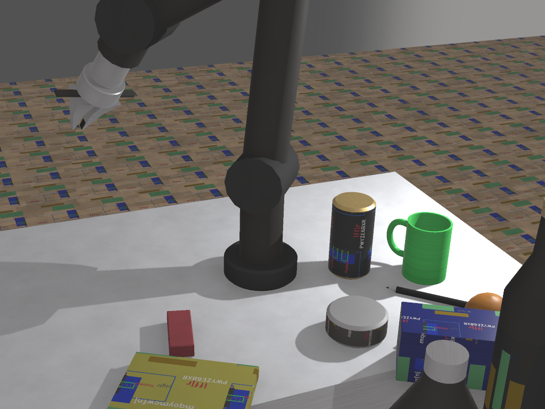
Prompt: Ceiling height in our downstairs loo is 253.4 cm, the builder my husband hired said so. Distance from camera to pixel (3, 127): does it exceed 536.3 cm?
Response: No.

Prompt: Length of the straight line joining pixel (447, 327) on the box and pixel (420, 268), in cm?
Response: About 23.5 cm.

